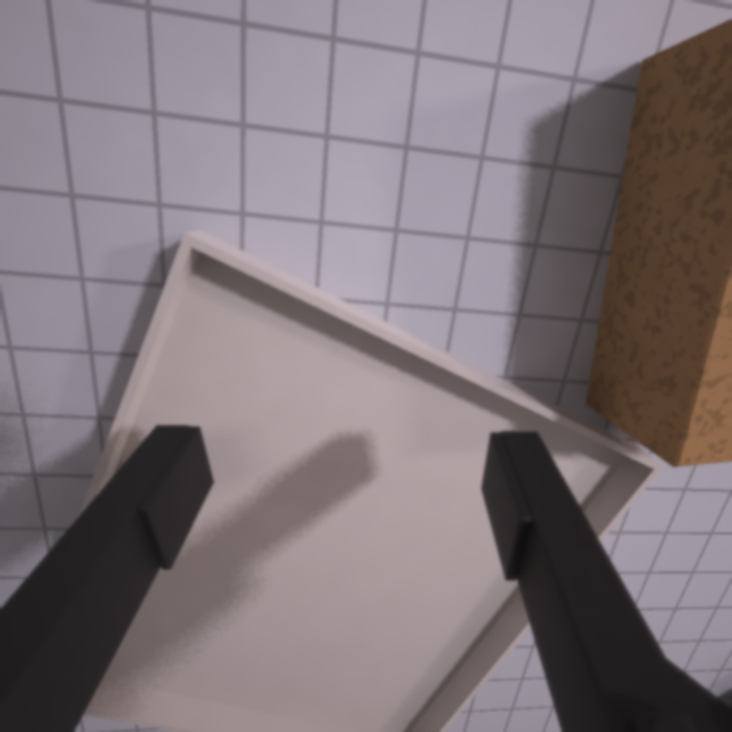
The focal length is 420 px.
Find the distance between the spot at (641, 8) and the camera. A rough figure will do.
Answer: roughly 5 inches
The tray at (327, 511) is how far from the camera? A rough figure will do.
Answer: roughly 6 inches
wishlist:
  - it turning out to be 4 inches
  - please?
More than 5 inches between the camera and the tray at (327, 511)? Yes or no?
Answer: yes
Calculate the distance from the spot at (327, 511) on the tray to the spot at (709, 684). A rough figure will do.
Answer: roughly 10 inches
